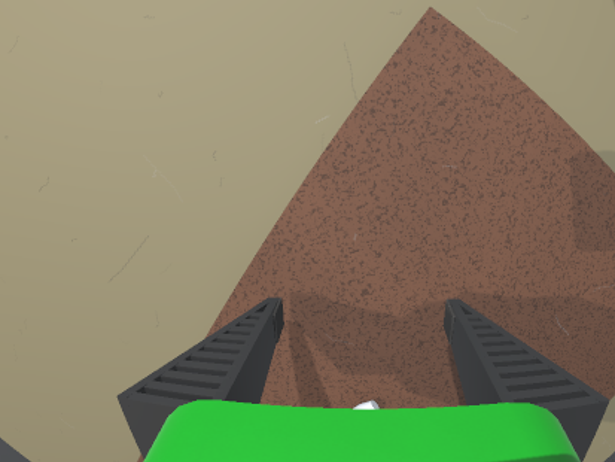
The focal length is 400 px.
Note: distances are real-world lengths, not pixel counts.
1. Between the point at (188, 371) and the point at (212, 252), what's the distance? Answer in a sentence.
From the point at (188, 371) to the point at (212, 252) it is 7.7 cm.
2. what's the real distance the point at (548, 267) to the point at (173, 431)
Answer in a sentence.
The distance from the point at (548, 267) to the point at (173, 431) is 17.7 cm.
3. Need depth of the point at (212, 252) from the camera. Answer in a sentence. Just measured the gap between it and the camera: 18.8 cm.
The range from the camera to the point at (212, 252) is 18.8 cm.
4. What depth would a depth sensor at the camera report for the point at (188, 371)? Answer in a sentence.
The z-distance from the camera to the point at (188, 371) is 11.9 cm.
